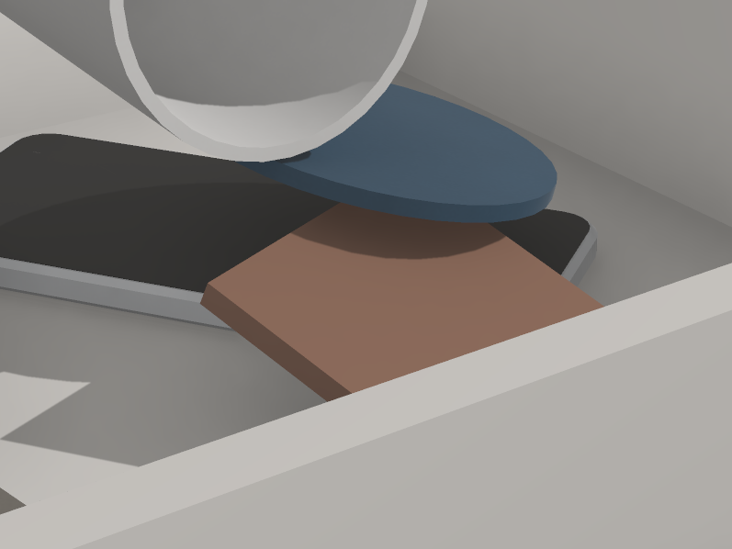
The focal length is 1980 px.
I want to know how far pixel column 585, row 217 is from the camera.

Depth: 50 cm.

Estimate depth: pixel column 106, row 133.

That's 54.8 cm.

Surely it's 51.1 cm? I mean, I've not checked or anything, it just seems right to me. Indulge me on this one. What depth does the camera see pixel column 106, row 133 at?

The camera is 54.8 cm from pixel column 106, row 133.

